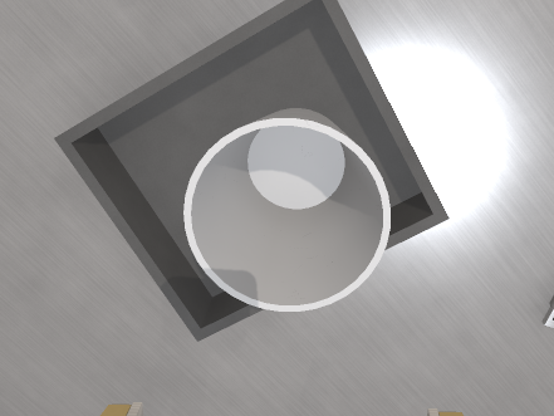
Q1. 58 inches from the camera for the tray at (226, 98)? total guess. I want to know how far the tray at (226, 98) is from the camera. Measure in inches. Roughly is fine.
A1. 12 inches

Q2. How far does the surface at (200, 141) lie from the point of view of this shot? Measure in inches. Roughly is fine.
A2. 13 inches

